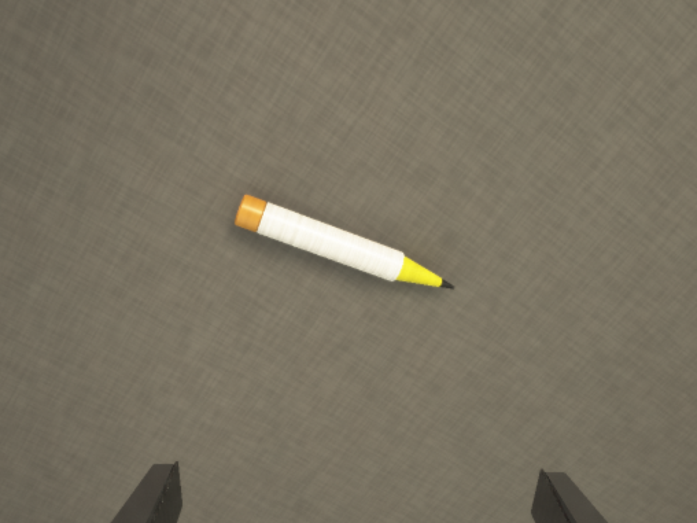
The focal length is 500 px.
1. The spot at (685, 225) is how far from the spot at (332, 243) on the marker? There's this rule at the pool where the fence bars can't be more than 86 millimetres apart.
Roughly 213 millimetres in a straight line.
